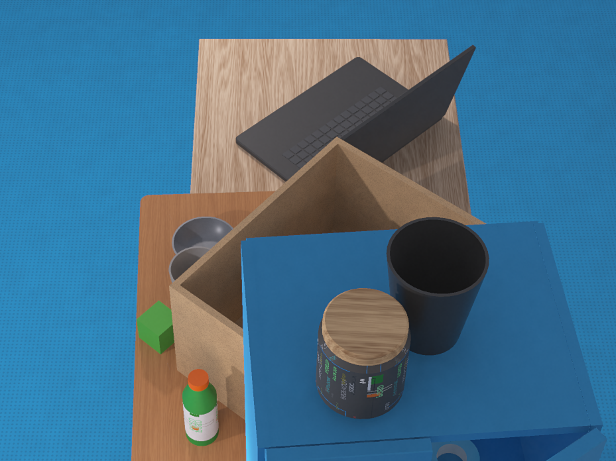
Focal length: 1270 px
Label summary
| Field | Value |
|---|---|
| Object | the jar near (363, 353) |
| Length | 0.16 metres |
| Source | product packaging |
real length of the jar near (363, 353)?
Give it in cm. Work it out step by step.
True size ≈ 16.0 cm (your figure)
There's nothing to calculate: the length is 16.0 cm.
